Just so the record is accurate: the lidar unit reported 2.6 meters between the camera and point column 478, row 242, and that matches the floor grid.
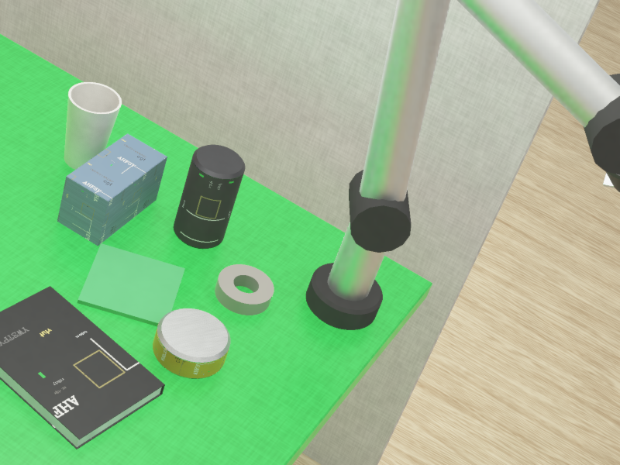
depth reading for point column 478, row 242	2.6 meters
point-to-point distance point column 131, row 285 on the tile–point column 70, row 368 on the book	0.2 meters
